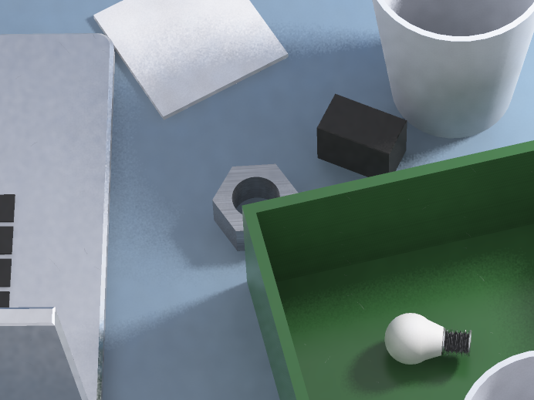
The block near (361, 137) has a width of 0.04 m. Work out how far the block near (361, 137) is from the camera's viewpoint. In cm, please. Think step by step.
Real size ≈ 4.0 cm (as stated)
Opposite edges: (319, 123), (403, 154)
Apparent size = √((403 - 319)² + (154 - 123)²) = 90 px
Focal length ≈ 2800 px
Distance from the camera = focal length × real size / apparent size = 2800 × 4.0 / 90 = 124.4 cm
